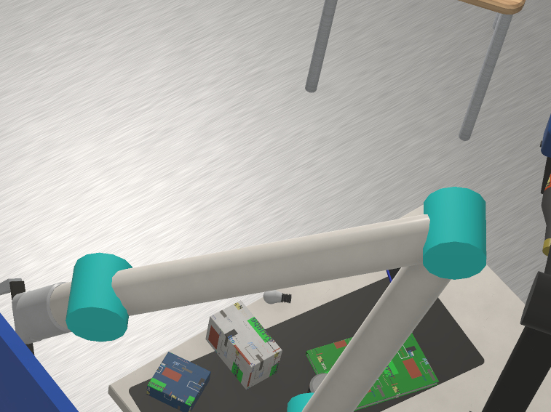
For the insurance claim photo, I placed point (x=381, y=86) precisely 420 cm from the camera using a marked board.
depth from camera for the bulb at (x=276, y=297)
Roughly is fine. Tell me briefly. The bulb at (x=276, y=297) has a depth from the camera of 302 cm.
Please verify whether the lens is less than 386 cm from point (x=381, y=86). no
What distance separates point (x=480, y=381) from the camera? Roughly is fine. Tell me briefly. Seen from the camera, point (x=480, y=381) lies at a depth of 299 cm.
